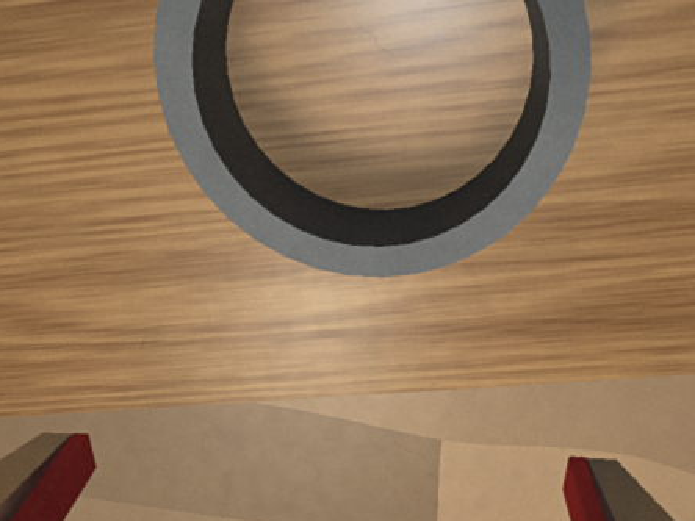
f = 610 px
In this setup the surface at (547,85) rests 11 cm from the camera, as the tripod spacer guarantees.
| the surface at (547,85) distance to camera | 11 cm. |
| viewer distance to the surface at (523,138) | 12 cm. |
